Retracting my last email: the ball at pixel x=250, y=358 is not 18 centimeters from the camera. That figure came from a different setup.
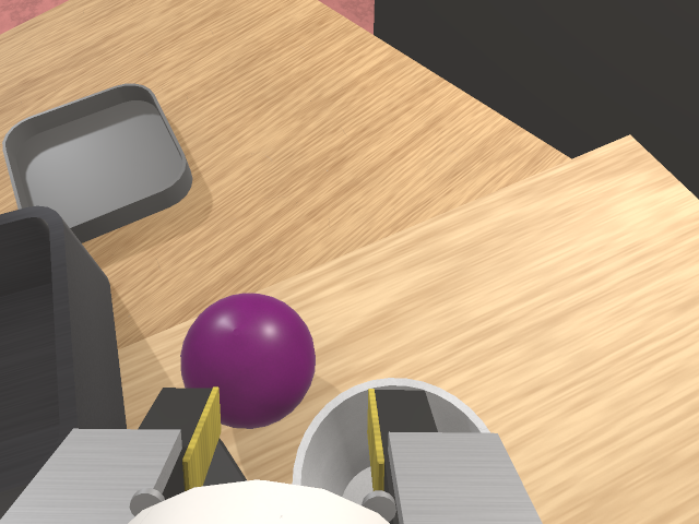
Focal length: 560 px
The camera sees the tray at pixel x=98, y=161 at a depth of 39.1 centimeters.
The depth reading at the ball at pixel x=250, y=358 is 24.5 centimeters.
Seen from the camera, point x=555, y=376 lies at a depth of 30.6 centimeters.
